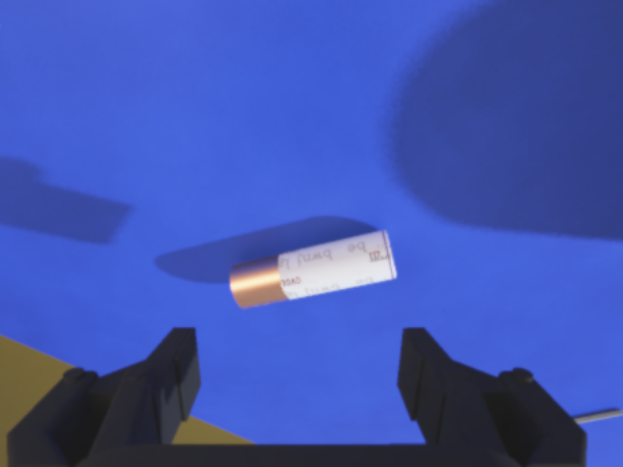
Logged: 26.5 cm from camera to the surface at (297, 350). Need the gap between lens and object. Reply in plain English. No need to estimate: it's 26.5 cm.
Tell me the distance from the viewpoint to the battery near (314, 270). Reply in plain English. That's 18.8 cm.
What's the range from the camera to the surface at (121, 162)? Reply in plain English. It's 17.9 cm away.
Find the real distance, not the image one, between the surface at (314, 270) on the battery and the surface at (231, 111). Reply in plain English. 8.5 cm
